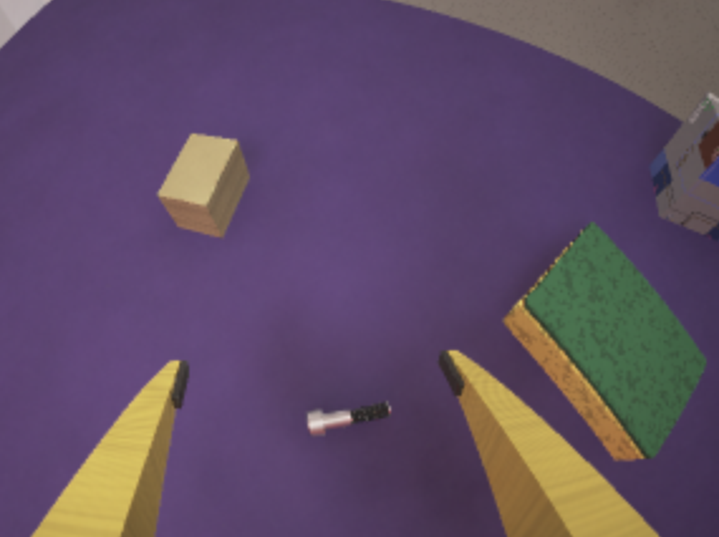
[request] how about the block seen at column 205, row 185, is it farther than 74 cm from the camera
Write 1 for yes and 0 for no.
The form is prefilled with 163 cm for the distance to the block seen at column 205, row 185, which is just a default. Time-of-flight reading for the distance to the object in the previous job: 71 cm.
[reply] 0
